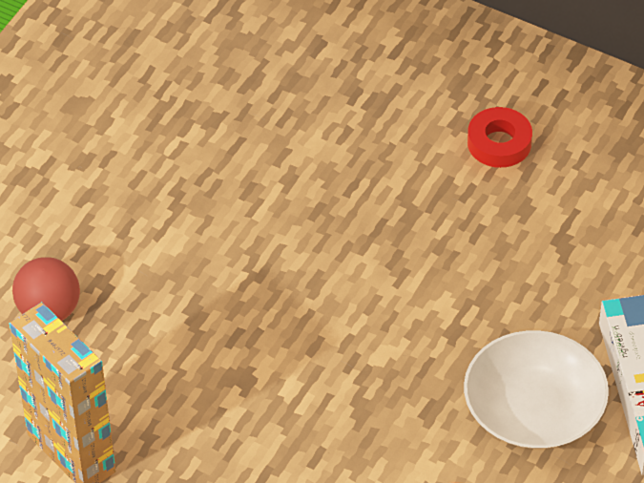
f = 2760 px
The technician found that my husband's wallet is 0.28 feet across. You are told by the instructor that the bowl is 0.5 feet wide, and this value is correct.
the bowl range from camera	9.8 feet
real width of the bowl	0.5 feet
